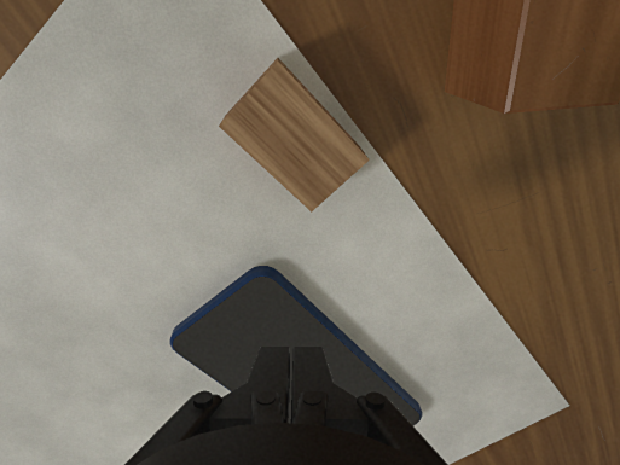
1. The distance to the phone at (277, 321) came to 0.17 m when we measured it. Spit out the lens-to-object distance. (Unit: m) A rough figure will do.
0.17 m
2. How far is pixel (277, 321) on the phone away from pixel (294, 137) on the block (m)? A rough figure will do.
about 0.09 m
